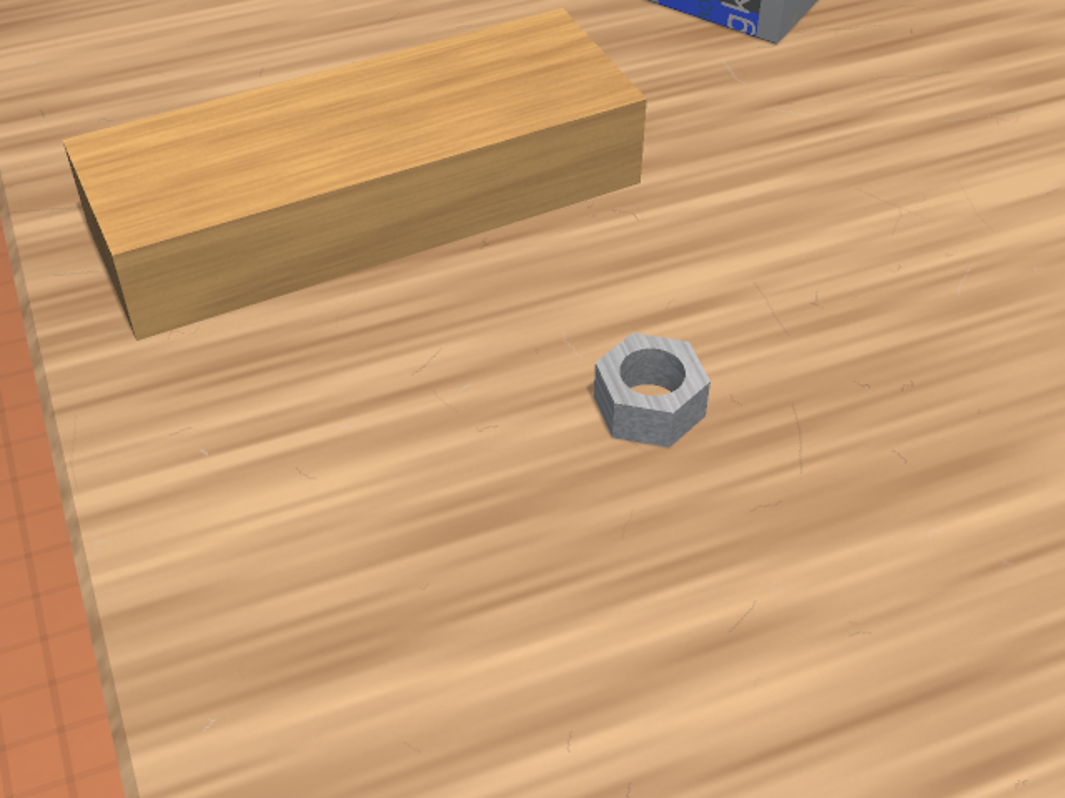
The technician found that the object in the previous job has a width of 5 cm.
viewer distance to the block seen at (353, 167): 24 cm
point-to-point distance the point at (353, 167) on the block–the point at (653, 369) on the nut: 6 cm
